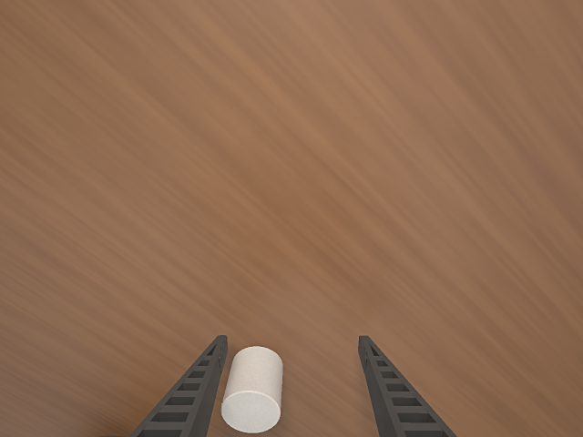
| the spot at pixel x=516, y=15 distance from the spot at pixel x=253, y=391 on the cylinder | 18 cm |
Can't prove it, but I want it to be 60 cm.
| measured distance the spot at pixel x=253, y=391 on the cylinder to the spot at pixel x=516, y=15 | 18 cm |
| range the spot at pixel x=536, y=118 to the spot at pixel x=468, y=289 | 8 cm |
